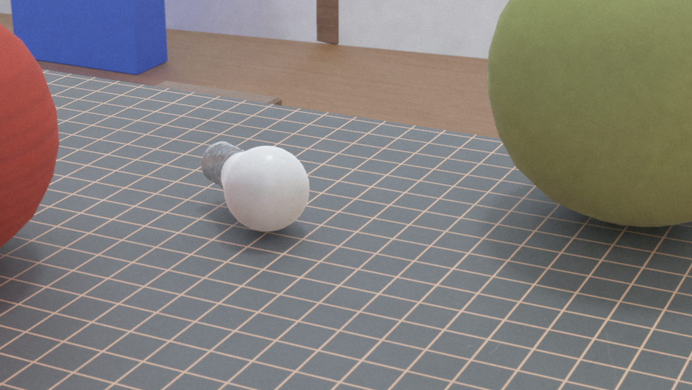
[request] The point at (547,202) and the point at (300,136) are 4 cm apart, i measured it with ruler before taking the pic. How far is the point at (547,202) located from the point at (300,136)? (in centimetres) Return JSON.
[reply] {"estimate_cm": 4}
